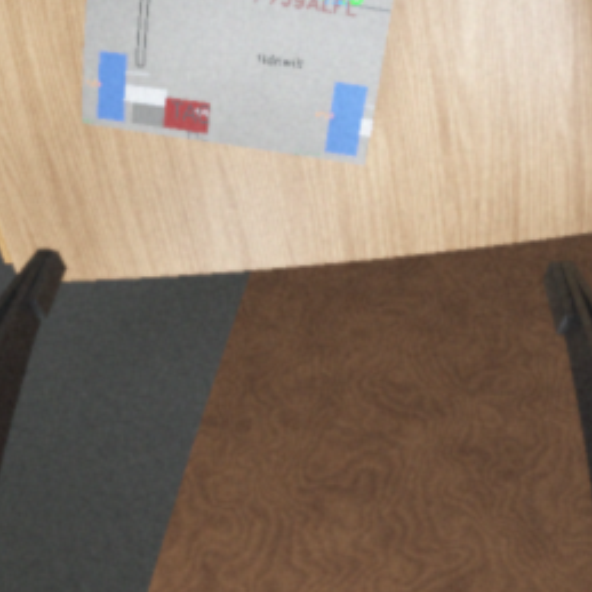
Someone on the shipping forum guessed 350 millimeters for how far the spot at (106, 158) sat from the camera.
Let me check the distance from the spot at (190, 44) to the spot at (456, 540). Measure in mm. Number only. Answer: 473
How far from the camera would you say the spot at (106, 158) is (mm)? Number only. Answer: 293
